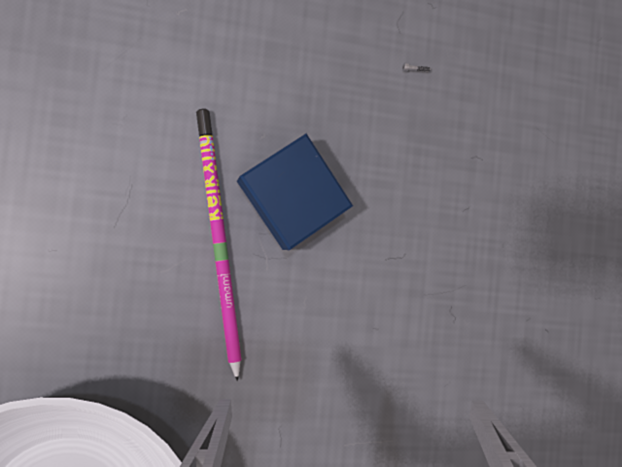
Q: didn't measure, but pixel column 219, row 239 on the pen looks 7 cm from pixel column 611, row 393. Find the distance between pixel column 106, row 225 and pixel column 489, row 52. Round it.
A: approx. 25 cm
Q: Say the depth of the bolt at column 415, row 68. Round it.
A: approx. 28 cm
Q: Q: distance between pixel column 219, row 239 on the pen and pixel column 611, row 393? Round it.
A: approx. 27 cm
